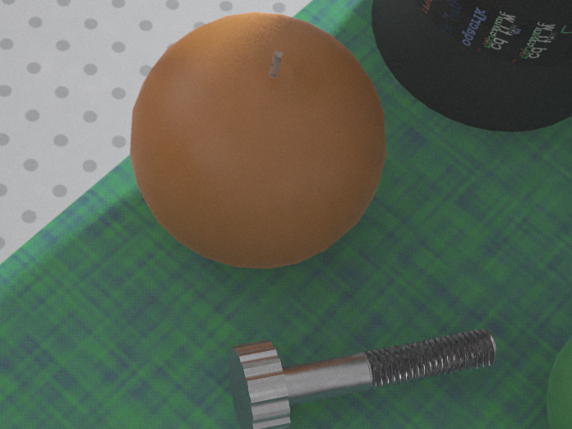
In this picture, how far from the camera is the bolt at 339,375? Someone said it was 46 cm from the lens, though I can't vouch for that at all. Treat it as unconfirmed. 40 cm
